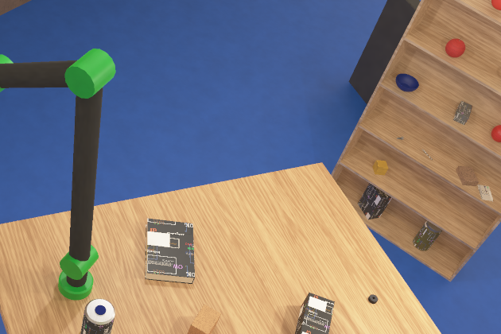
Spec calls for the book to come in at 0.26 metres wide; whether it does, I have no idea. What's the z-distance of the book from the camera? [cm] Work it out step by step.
Actual size ≈ 13.1 cm
Endpoints: (145, 251), (193, 251)
Size in pixels = 193 − 145 = 48 px
Focal length ≈ 730 px
Distance from the camera = focal length × actual size ÷ size in pixels = 730 × 13.1 ÷ 48 = 199.2 cm
